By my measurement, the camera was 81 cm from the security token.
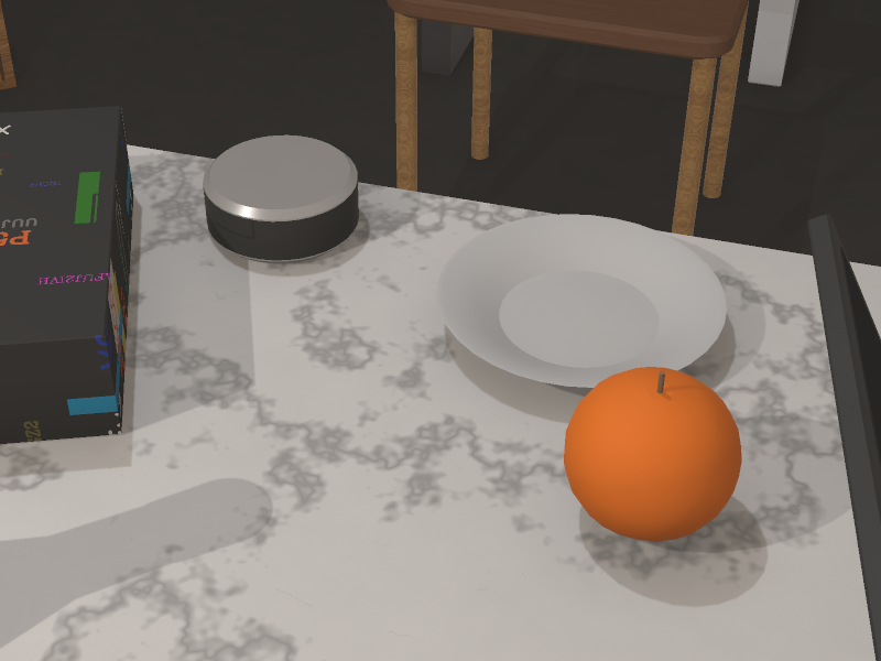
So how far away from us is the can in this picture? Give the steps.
True size: about 8.2 cm
Edge pixels: (205, 199), (357, 199)
Size in pixels = 357 - 205 = 152 px
Focal length: about 1480 px
Distance = focal length * true size / size in pixels = 1480 * 8.2 / 152 = 79.8 cm
